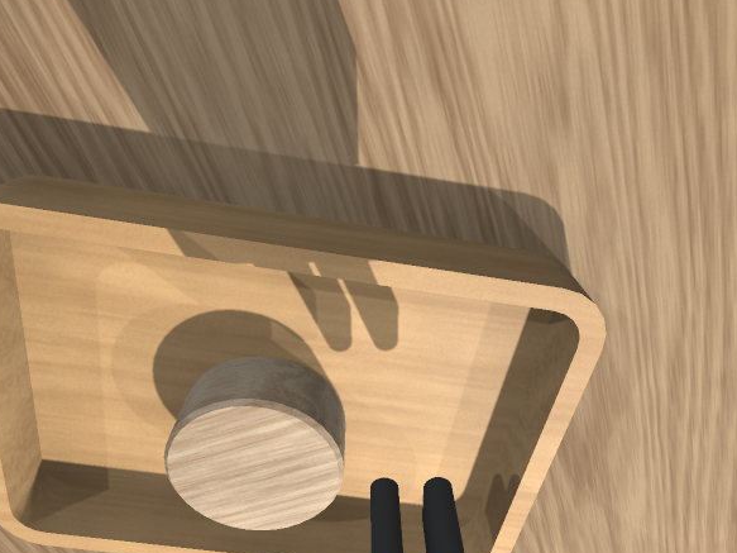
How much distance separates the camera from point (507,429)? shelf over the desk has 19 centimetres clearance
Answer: ~17.3 centimetres.
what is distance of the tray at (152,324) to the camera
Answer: ~15.3 centimetres.
